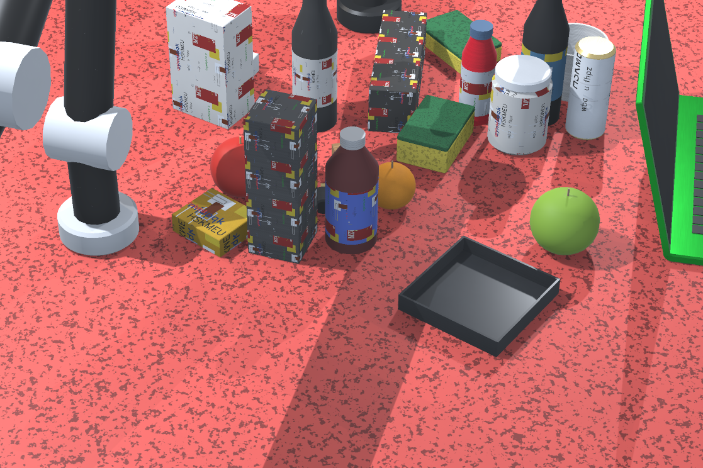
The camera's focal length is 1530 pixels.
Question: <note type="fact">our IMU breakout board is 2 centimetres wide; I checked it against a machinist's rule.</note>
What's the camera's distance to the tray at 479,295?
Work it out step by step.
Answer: Physical size ≈ 14.4 cm
Opposite edges: (426, 268), (532, 320)
Size in the image = √((532 − 426)² + (320 − 268)²) = 118 px
Depth = focal length × physical size / size in the image = 1530 × 14.4 / 118 = 186.7 cm
